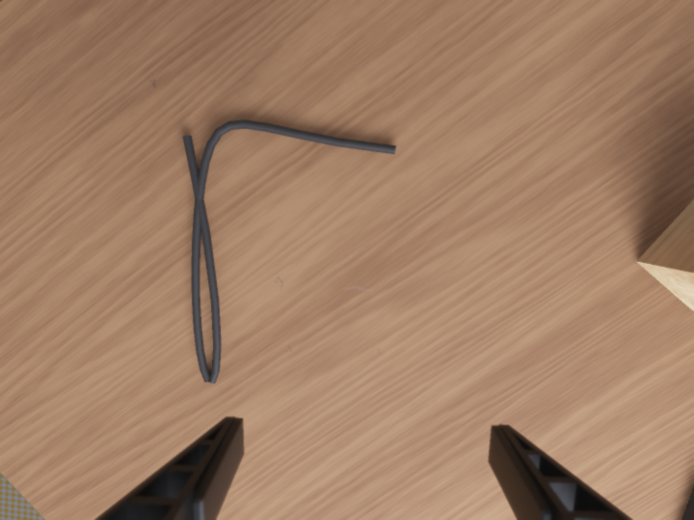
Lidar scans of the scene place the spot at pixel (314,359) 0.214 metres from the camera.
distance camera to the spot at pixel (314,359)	0.214 metres
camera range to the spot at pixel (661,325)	0.211 metres
